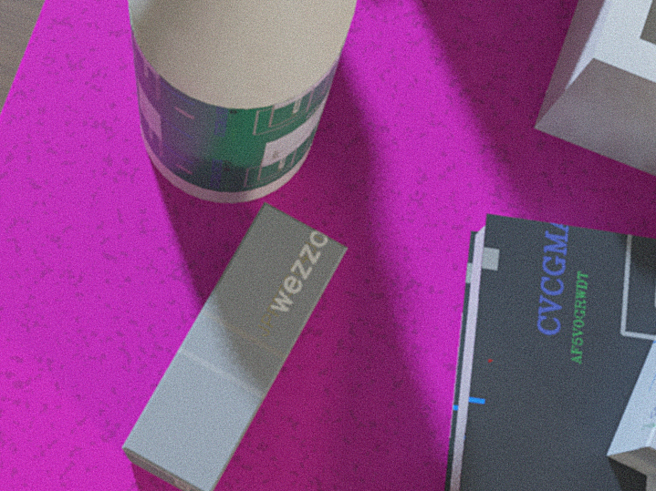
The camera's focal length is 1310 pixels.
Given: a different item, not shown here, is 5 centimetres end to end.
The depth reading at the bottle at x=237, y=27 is 34.8 centimetres.
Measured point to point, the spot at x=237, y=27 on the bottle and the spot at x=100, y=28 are 16.2 centimetres apart.
